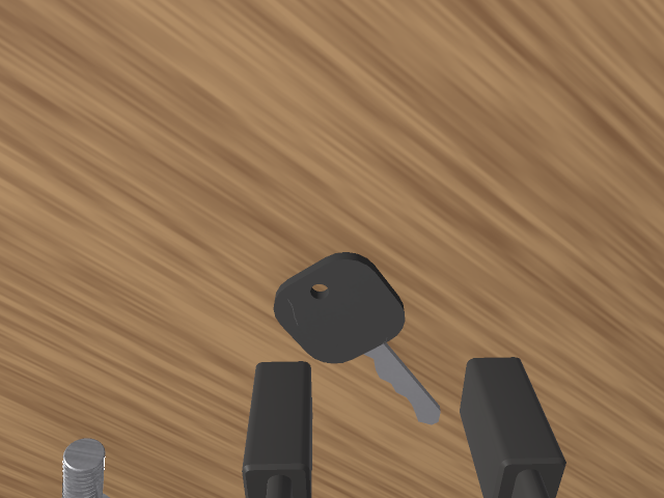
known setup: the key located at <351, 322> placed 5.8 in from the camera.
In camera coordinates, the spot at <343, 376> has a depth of 6.4 in.
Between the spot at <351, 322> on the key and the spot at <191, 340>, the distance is 1.8 in.
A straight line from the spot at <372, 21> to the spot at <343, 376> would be 3.7 in long.
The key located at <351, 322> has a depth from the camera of 5.8 in.
